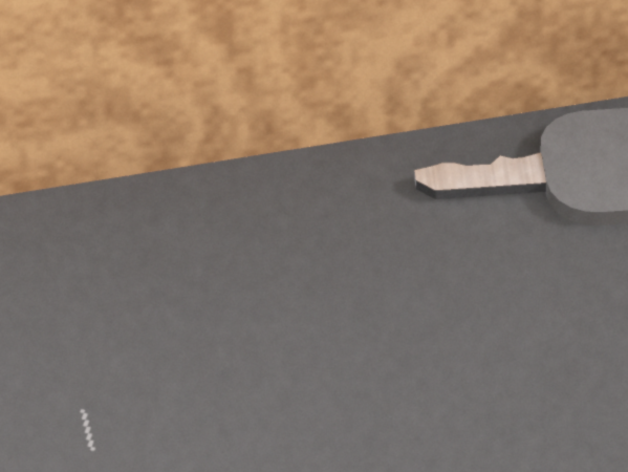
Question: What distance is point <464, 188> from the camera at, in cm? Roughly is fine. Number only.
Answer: 64

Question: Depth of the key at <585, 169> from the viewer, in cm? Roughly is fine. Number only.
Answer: 64

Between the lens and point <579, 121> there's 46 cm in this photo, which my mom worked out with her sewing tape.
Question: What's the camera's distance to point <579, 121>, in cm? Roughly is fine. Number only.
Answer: 46

